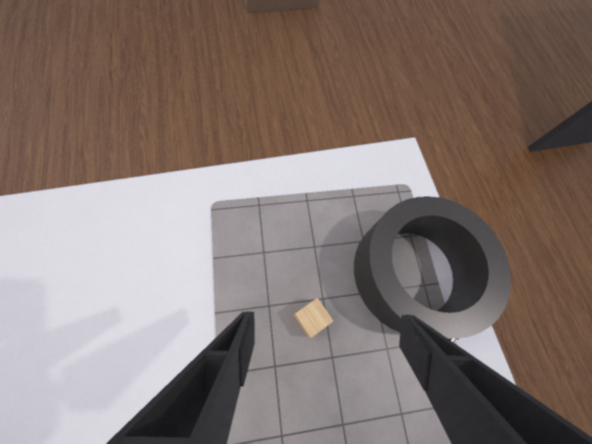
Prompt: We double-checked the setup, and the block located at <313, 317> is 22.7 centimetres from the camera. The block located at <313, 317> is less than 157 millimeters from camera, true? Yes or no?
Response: no

